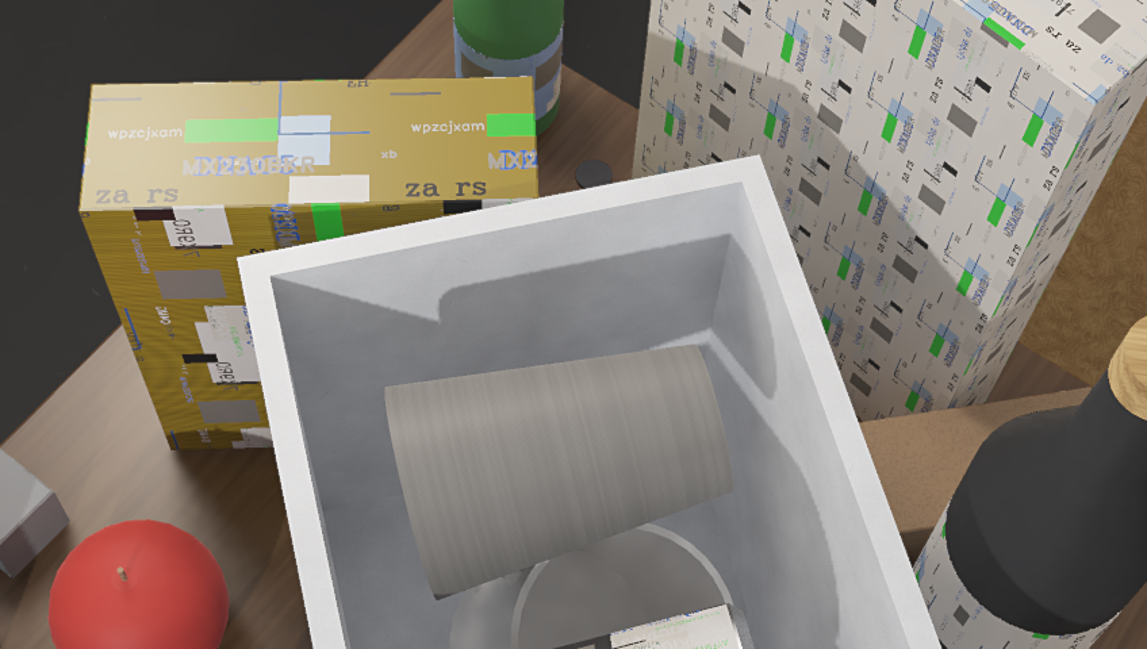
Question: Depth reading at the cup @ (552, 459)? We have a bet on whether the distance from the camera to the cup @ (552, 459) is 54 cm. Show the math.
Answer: Physical size ≈ 6.5 cm
Edge pixels: (539, 365), (584, 545)
Size in pixels = √((584 − 539)² + (545 − 365)²) = 186 px
Focal length ≈ 1790 px
Depth = focal length × physical size ÷ size in pixels = 1790 × 6.5 ÷ 186 = 62.6 cm
